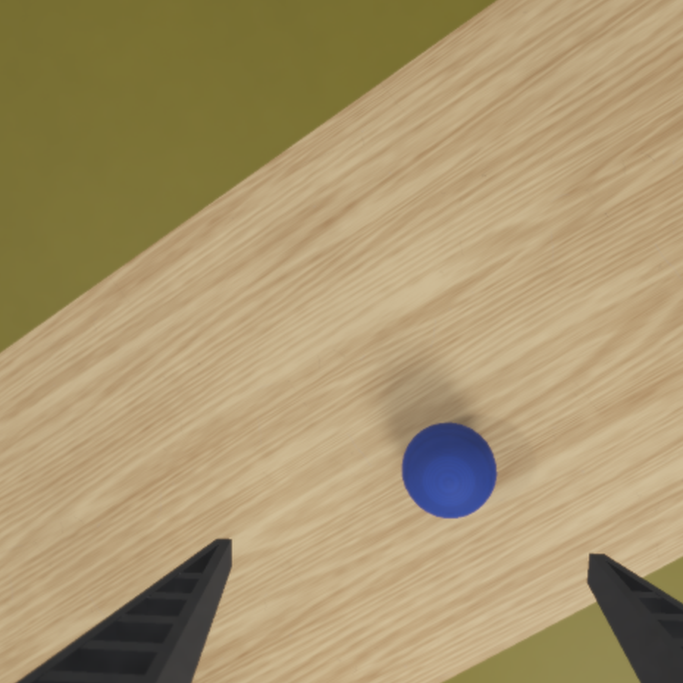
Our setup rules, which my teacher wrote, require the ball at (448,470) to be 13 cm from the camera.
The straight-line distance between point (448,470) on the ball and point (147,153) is 22 cm.
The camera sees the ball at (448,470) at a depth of 28 cm.
